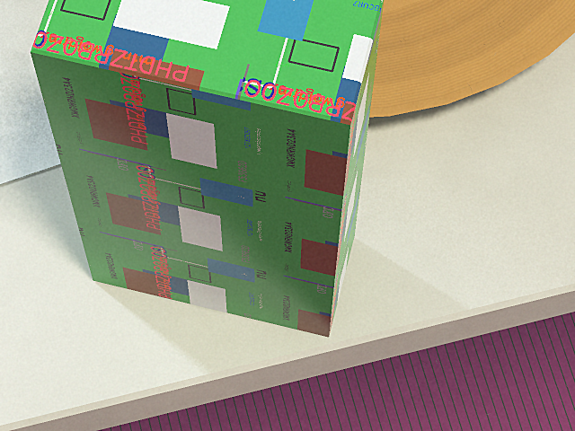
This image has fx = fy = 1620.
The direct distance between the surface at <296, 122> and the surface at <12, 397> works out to 19 cm.
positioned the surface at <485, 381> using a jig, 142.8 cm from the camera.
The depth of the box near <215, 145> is 45.3 cm.
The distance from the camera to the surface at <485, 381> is 142.8 cm.
